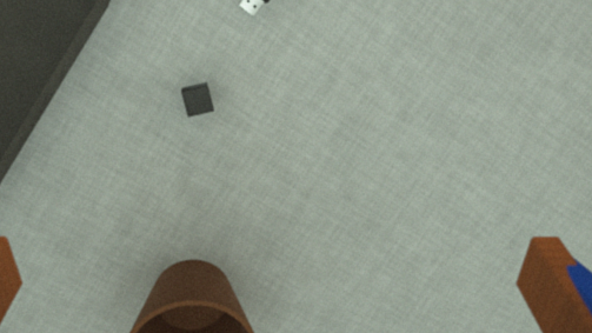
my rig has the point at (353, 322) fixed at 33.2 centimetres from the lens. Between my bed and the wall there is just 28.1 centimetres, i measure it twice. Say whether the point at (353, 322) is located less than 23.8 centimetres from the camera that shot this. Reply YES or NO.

NO

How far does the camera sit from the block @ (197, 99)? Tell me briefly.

That's 26.3 centimetres.

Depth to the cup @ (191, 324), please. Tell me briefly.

It's 30.9 centimetres away.

